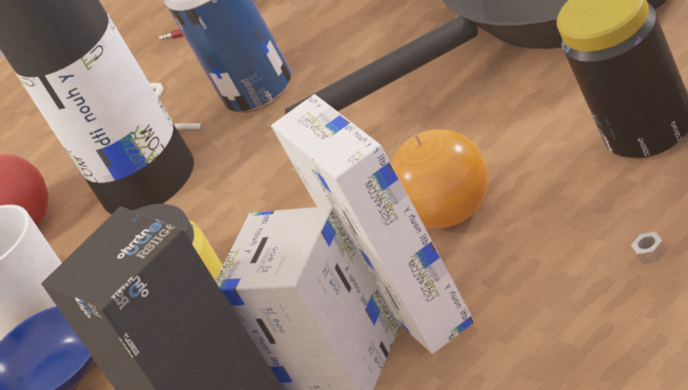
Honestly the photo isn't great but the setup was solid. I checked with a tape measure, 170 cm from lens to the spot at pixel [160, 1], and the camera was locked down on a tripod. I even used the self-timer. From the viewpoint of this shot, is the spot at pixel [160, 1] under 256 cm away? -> yes
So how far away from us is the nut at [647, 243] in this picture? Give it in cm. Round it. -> 121
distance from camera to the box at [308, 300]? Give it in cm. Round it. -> 116
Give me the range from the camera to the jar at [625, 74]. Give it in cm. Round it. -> 123
